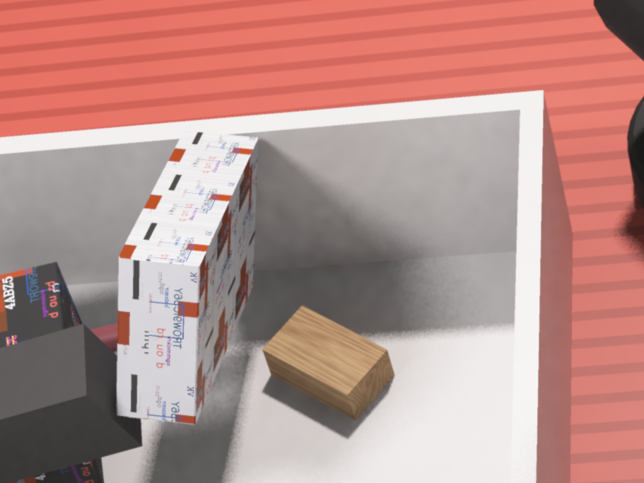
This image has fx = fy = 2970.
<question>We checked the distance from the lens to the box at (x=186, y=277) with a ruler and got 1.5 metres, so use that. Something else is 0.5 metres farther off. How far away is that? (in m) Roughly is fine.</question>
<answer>2 metres</answer>
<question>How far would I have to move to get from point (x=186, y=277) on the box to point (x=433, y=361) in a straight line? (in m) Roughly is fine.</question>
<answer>about 0.2 metres</answer>
